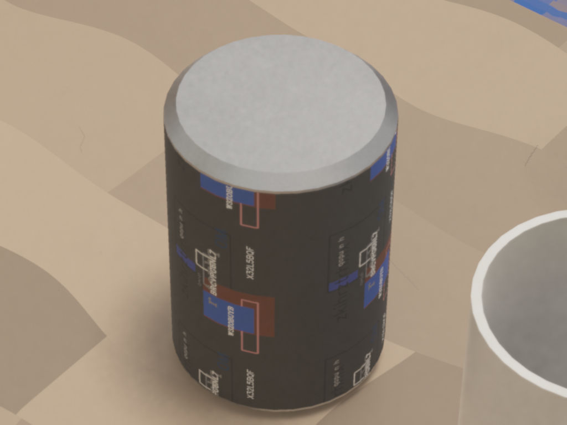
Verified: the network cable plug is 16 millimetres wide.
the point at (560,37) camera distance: 865 millimetres
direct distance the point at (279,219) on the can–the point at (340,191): 21 millimetres
